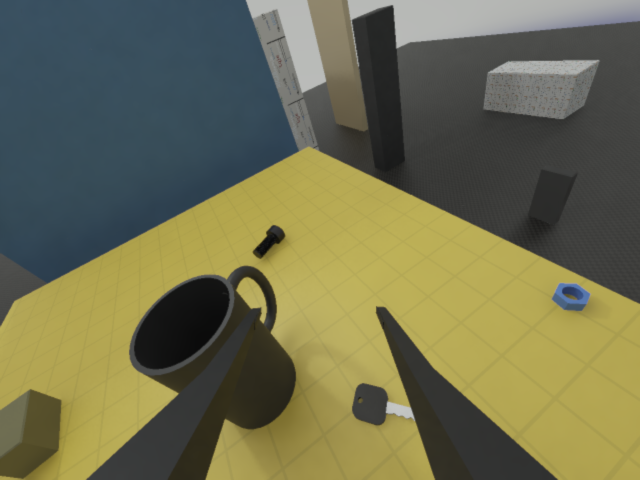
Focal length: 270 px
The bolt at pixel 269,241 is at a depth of 36 centimetres.
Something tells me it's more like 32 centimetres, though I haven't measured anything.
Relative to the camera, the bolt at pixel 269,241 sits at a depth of 36 centimetres.
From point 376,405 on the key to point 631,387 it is 16 centimetres.
